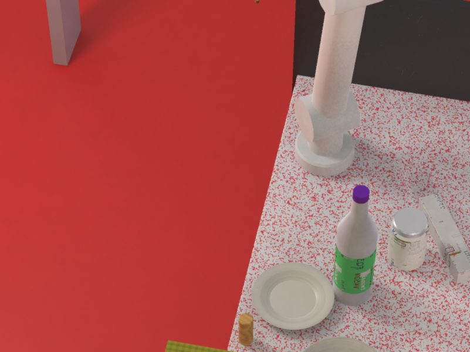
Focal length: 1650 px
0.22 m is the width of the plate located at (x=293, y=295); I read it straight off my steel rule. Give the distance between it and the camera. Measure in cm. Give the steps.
Physical size = 22.0 cm (given)
Edge pixels: (252, 295), (334, 295)
Size in pixels = 334 - 252 = 82 px
Depth = focal length * physical size / size in pixels = 1650 * 22.0 / 82 = 442.7 cm
